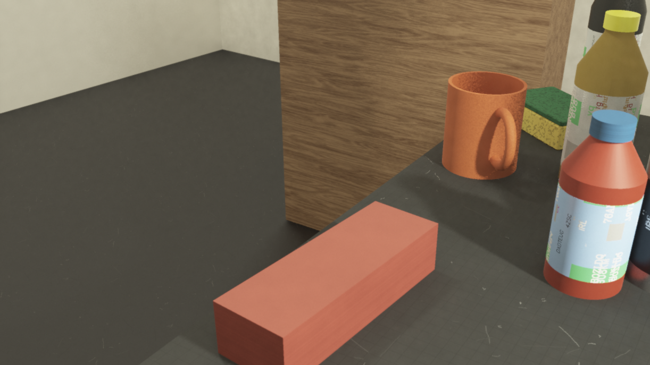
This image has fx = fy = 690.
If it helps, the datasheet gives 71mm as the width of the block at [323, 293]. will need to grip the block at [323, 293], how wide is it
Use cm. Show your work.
Actual size ≈ 7.1 cm, as given
So the width is 7.1 cm.
